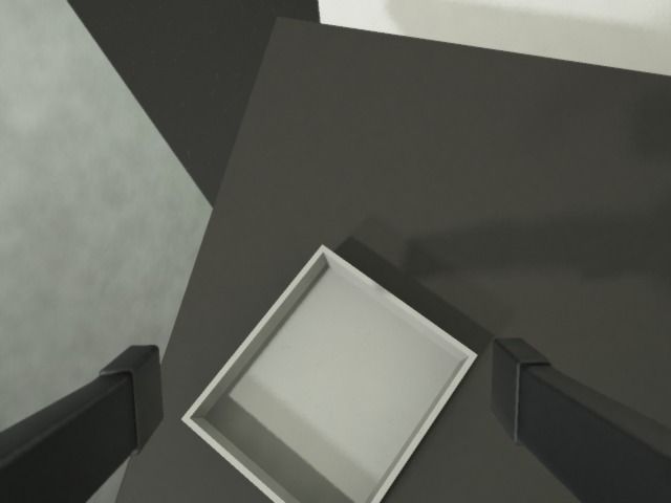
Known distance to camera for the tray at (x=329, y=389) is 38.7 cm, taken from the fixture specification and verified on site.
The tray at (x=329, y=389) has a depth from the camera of 38.7 cm.
